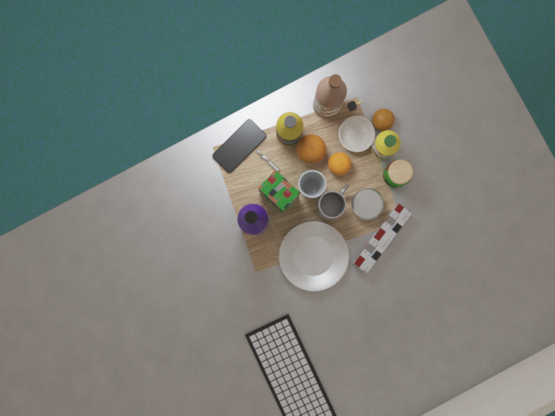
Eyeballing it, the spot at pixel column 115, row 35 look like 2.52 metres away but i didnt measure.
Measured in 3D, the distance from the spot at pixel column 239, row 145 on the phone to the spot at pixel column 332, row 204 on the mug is 0.3 metres.
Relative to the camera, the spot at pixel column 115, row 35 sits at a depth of 2.82 metres.
